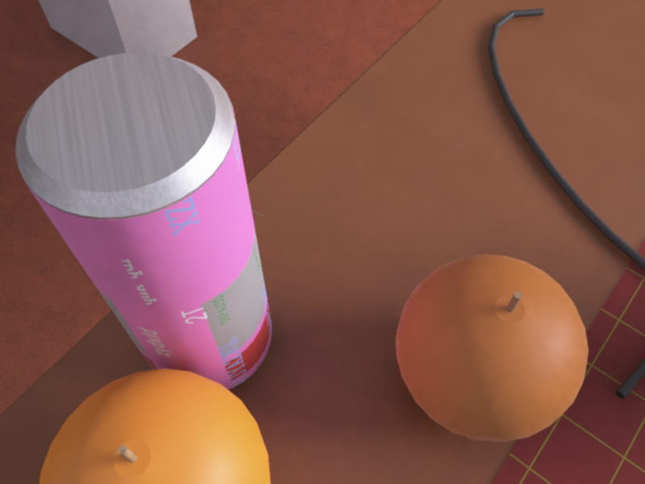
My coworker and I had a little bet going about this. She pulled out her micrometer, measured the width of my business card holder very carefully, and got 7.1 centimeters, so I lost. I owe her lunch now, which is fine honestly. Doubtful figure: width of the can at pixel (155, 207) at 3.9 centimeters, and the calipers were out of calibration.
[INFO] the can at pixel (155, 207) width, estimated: 5.3 centimeters.
